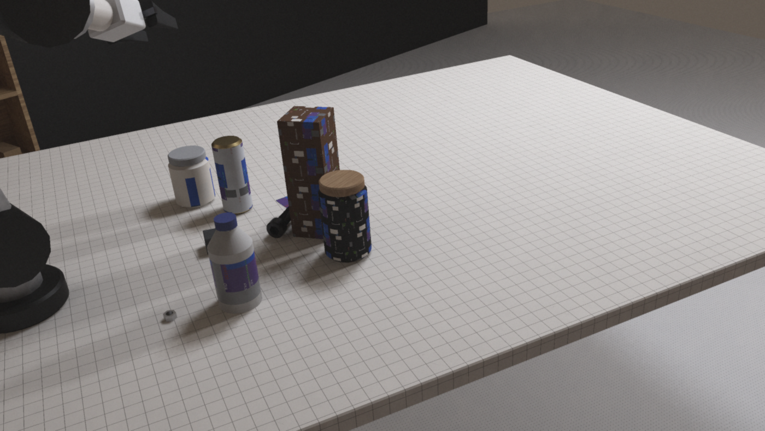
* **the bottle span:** 5.7 inches
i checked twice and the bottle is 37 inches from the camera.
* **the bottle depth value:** 37 inches
